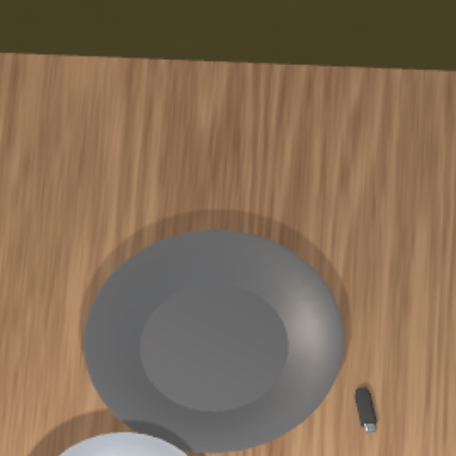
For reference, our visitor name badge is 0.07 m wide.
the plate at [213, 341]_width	0.21 m
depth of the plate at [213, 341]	3.13 m
